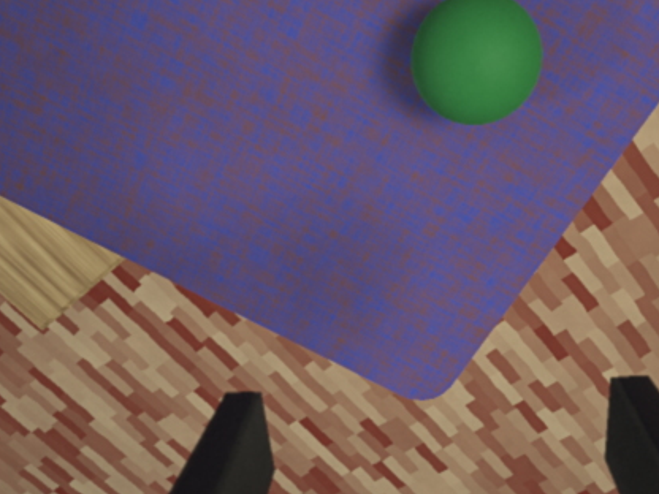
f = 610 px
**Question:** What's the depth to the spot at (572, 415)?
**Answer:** It's roughly 97.3cm from the lens.

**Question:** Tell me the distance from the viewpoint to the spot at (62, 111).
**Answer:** It's roughly 25.4cm from the lens.

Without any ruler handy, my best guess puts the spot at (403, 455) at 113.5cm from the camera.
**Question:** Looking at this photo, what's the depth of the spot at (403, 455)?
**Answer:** Its depth is about 106.7cm.

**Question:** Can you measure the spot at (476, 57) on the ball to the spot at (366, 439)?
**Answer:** About 97.5cm.

